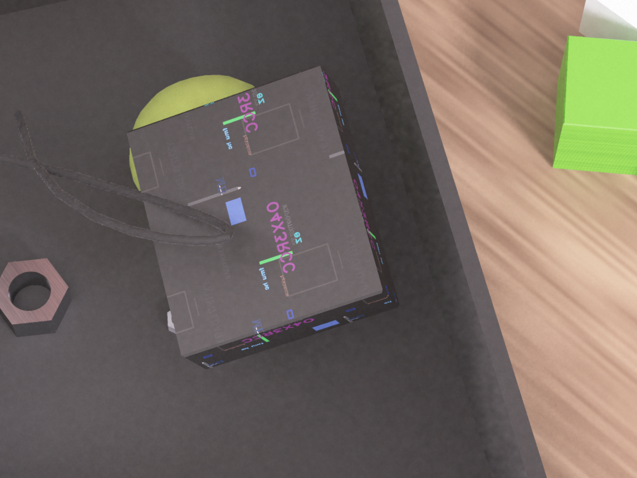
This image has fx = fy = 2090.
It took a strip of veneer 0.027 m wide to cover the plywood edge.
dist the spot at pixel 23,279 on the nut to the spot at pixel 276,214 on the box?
about 0.127 m
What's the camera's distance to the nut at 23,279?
about 0.802 m
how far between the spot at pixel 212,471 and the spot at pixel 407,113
about 0.152 m
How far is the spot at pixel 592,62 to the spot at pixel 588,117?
about 0.024 m
